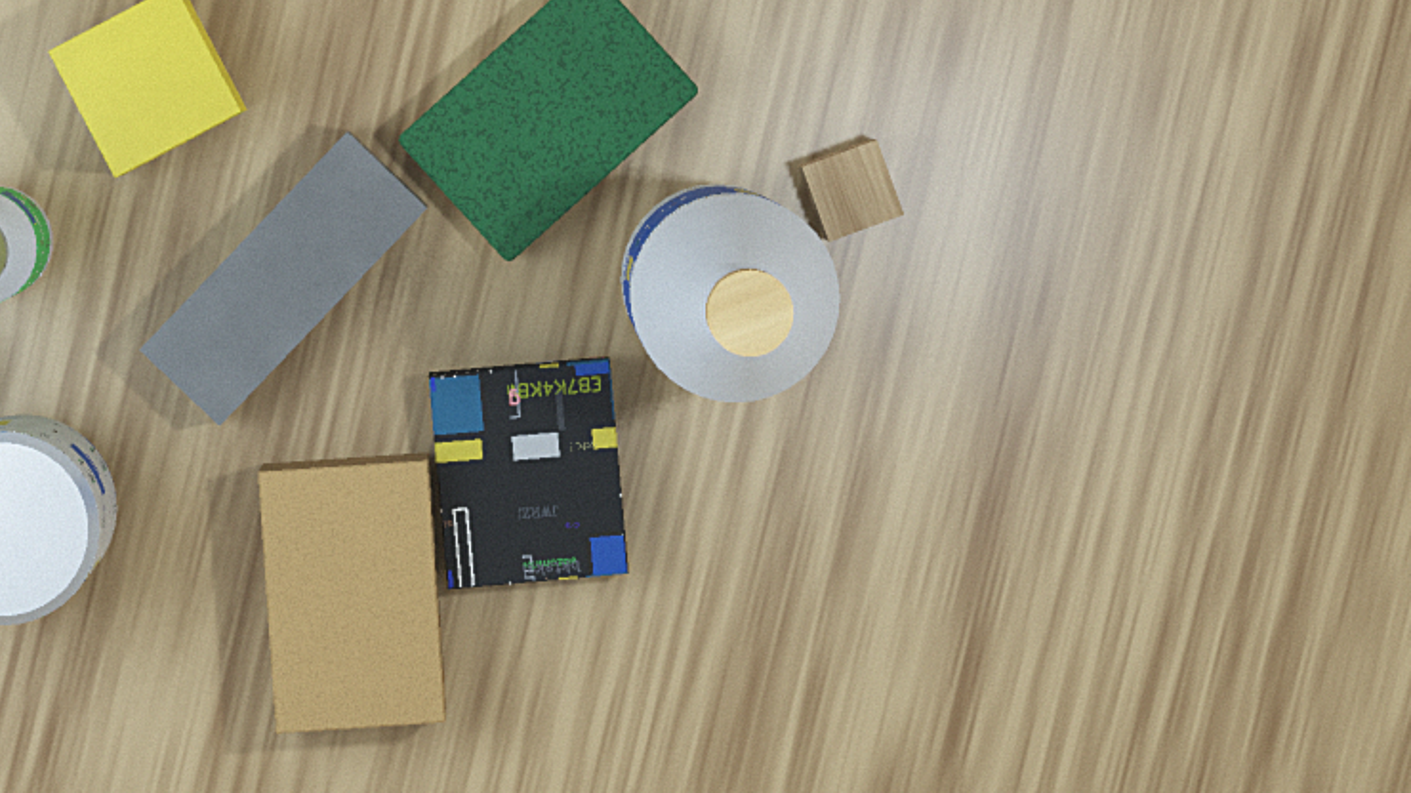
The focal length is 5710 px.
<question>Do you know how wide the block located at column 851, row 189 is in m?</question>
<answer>0.03 meters</answer>
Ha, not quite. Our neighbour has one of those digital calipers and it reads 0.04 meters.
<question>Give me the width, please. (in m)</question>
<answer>0.04 meters</answer>
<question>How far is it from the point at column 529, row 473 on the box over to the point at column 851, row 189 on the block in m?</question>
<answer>0.21 meters</answer>
